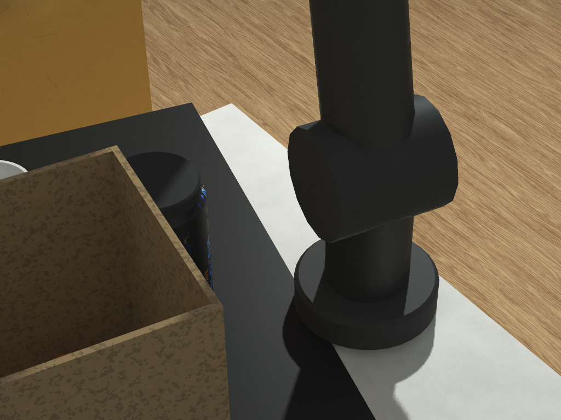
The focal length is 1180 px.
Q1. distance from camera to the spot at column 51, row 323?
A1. The spot at column 51, row 323 sits 39 inches from the camera.

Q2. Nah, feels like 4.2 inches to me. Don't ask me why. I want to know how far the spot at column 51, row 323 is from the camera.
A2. The z-distance from the camera to the spot at column 51, row 323 is 39 inches.

